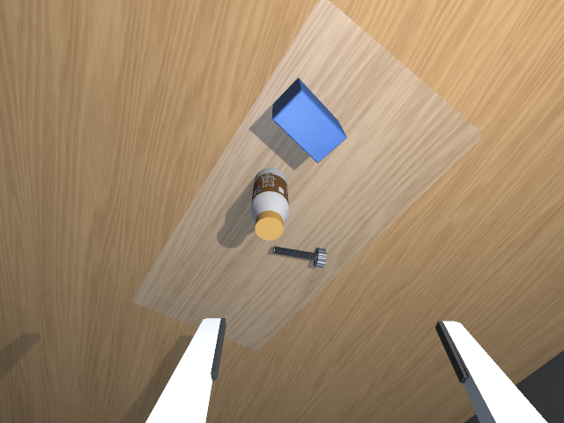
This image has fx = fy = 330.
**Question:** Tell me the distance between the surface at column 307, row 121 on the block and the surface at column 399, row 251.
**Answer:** approximately 27.6 cm

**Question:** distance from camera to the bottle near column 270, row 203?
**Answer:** approximately 35.4 cm

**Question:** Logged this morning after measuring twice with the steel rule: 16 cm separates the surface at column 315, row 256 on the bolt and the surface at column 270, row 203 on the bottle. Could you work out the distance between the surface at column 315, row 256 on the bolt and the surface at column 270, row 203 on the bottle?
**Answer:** 16 cm

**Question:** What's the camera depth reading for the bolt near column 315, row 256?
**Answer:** approximately 48.4 cm

